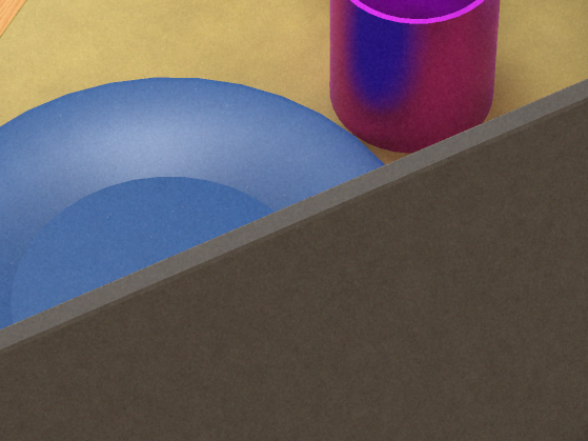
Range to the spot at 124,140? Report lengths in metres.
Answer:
About 1.42 metres from the camera.
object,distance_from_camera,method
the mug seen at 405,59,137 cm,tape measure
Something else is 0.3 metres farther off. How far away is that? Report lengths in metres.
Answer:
Going by the figure you gave, it's 1.67 metres.
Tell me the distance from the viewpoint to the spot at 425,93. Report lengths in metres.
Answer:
1.39 metres.
